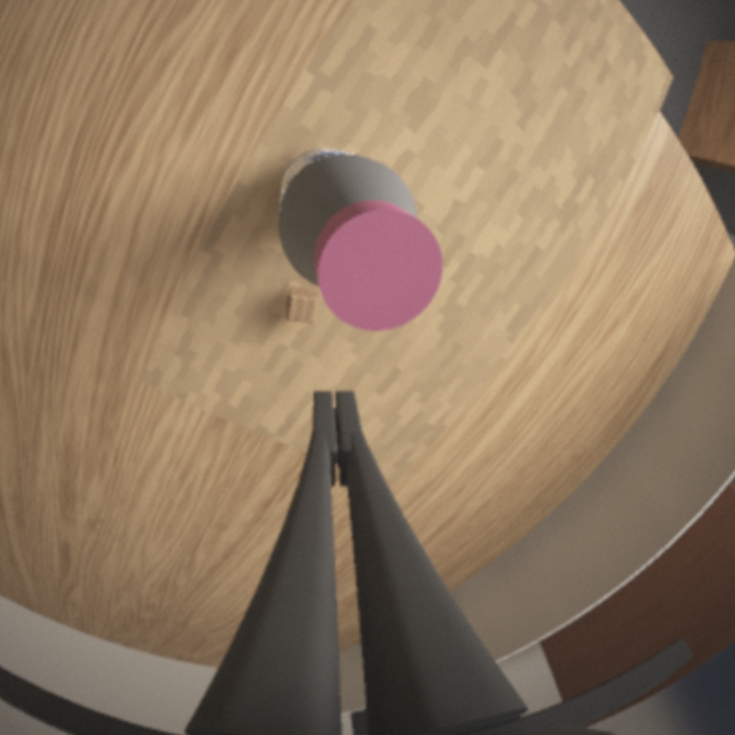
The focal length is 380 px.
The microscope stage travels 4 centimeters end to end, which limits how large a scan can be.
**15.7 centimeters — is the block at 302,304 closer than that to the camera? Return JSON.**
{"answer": false}

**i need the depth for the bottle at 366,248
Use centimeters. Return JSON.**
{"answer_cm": 8.2}

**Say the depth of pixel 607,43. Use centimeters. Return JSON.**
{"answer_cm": 18.4}

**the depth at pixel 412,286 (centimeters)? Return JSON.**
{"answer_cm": 9}

